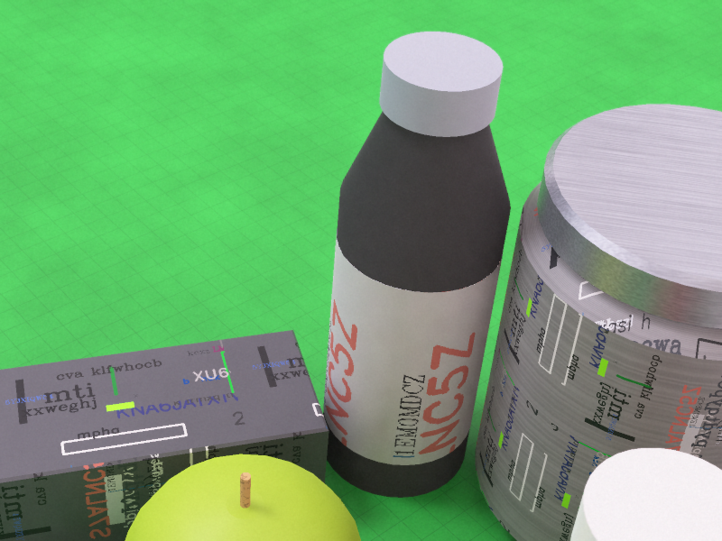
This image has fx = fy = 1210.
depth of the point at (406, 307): 32.4 cm
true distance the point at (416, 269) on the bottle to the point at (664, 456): 11.6 cm
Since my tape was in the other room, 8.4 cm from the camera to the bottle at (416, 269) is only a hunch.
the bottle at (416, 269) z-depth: 31.5 cm
